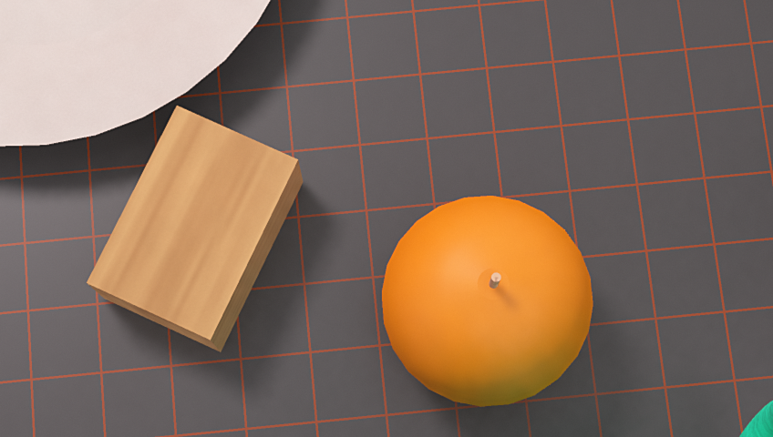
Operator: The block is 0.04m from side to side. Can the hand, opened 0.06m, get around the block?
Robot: Yes
